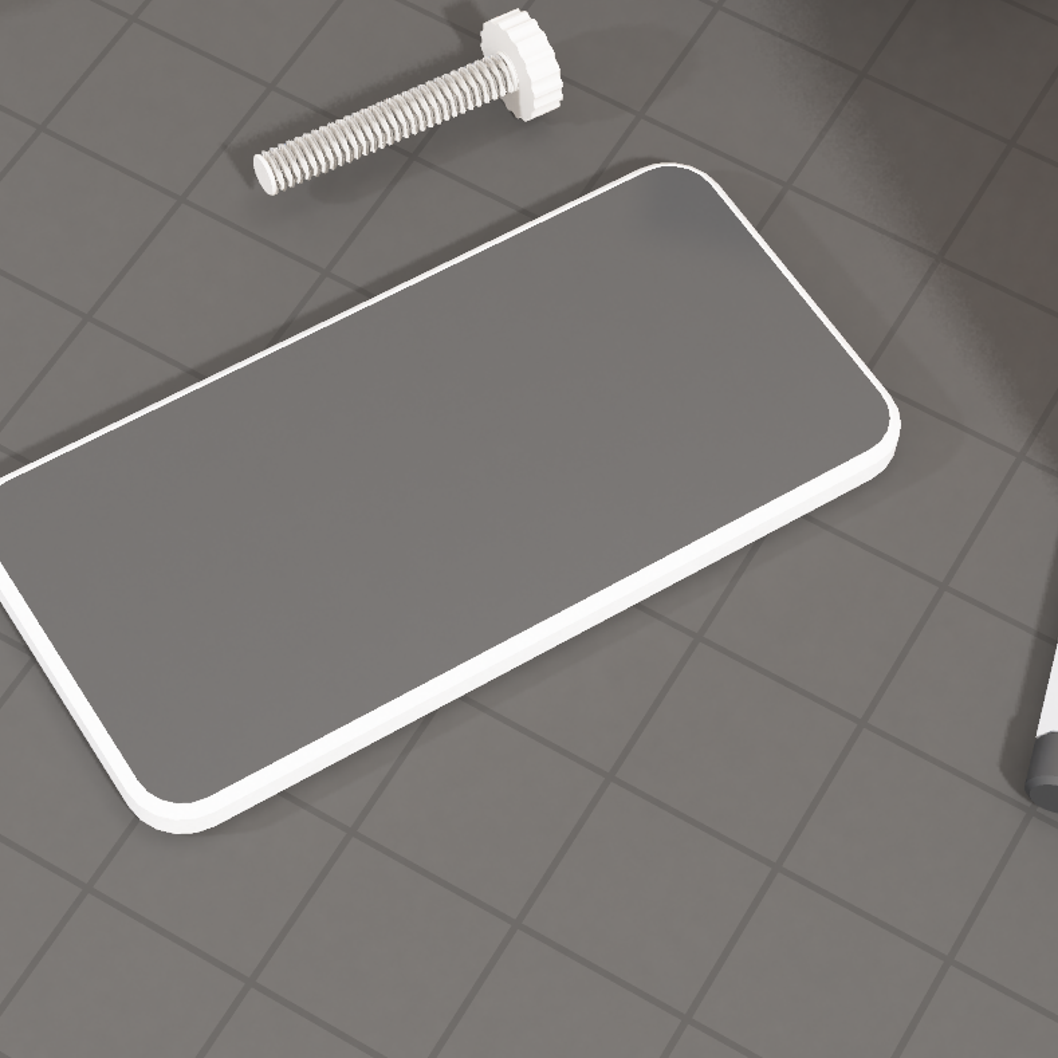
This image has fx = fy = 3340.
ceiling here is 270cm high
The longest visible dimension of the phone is 14.7cm.
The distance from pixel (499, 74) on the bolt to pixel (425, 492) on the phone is 8.6cm.
